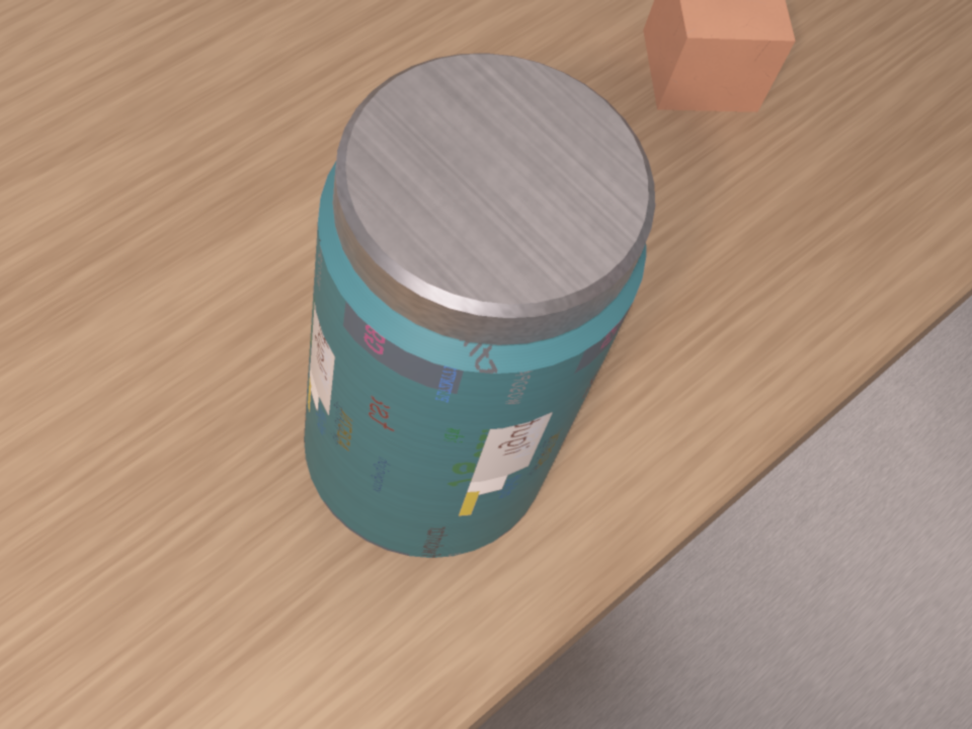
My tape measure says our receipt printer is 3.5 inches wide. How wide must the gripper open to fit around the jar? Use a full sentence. The span of the jar from edge to edge is 2.6 inches.
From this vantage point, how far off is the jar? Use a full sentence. The depth of the jar is 9.8 inches.
